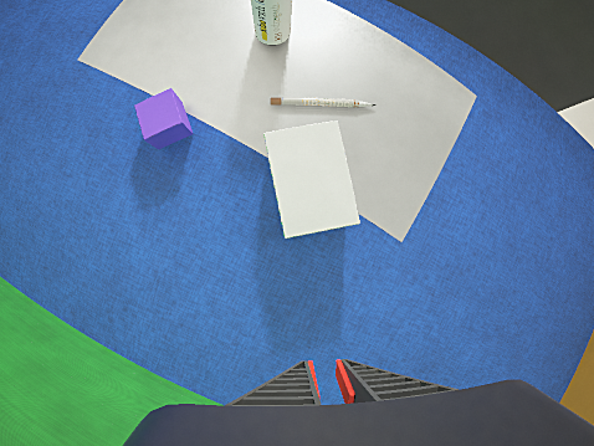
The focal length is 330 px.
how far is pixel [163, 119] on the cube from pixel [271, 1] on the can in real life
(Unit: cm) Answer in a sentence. My estimate is 19.6 cm.
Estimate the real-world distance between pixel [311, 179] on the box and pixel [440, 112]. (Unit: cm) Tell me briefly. roughly 25.6 cm
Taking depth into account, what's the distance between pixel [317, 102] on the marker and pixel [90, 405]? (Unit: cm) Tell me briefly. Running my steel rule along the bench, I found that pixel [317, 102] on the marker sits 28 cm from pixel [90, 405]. 28 cm, as you mentioned.
